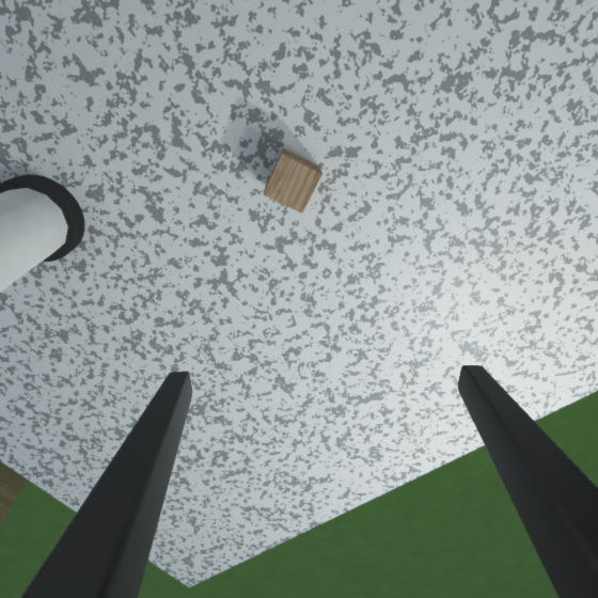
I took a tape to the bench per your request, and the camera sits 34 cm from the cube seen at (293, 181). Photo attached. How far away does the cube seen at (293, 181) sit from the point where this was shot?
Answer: 34 cm.
